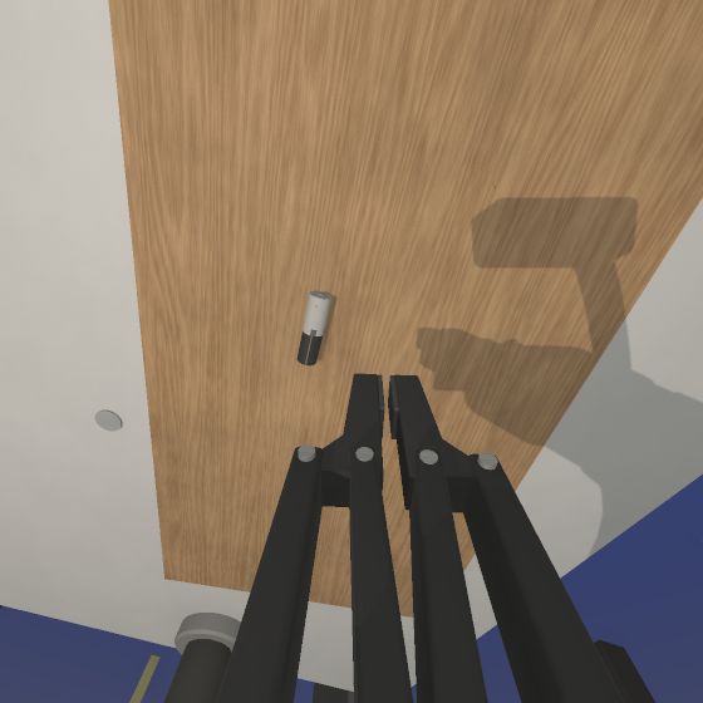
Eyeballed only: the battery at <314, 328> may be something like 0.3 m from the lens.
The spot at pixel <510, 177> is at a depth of 0.179 m.
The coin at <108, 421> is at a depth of 0.267 m.
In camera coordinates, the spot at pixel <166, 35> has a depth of 0.157 m.
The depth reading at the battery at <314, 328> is 0.208 m.
